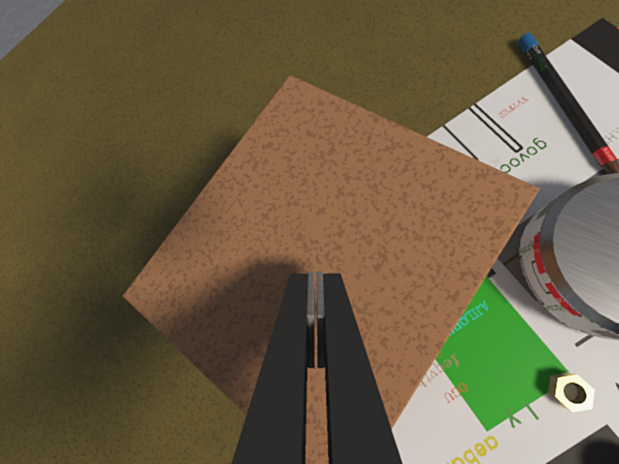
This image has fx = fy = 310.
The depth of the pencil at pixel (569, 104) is 20 centimetres.
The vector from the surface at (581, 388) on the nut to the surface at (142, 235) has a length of 30 centimetres.
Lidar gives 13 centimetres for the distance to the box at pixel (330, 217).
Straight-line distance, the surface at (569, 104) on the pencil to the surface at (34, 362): 46 centimetres.
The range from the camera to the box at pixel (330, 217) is 13 centimetres.
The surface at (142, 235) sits 27 centimetres from the camera.
